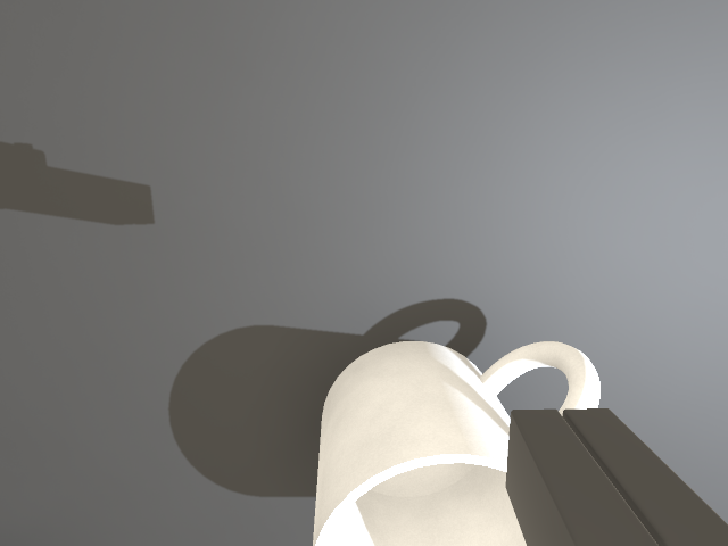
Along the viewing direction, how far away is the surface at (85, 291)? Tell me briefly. 21.1 cm from the camera.
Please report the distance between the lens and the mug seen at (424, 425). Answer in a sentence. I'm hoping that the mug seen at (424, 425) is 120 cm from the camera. I'd estimate 15.7 cm.
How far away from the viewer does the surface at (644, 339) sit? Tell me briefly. Estimated at 22.9 cm.
